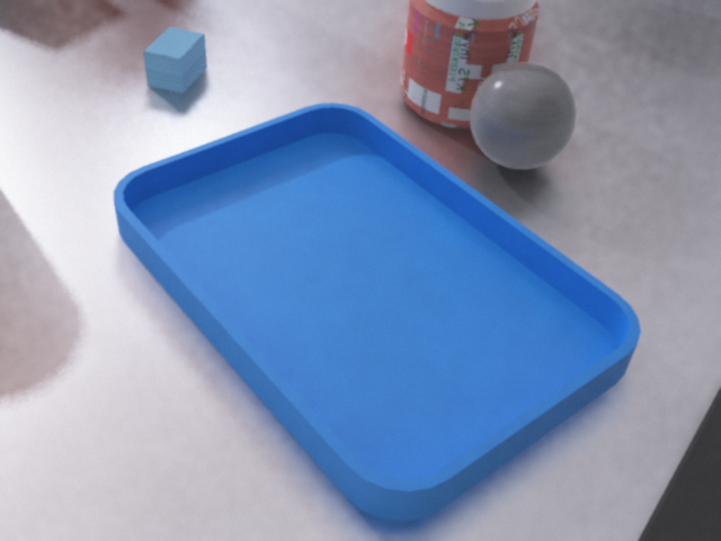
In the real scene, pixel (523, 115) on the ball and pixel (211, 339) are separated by 22.8cm, point to point.
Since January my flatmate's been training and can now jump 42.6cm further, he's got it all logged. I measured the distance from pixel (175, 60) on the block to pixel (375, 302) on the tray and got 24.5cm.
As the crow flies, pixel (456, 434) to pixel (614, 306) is 11.2cm.
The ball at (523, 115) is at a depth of 50.8cm.
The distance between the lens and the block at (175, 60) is 58cm.
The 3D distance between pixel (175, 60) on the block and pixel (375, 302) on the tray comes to 24.5cm.
